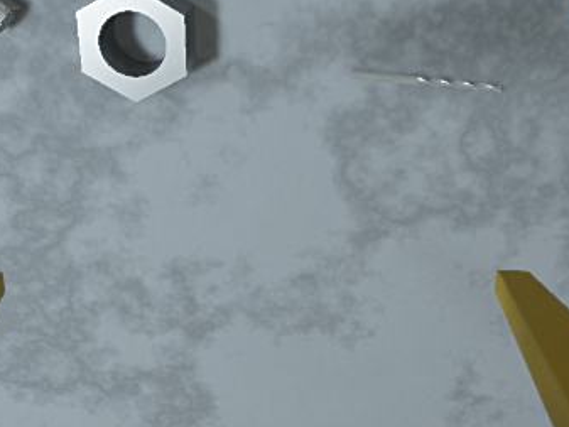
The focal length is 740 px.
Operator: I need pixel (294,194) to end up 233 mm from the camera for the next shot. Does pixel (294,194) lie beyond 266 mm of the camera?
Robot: yep
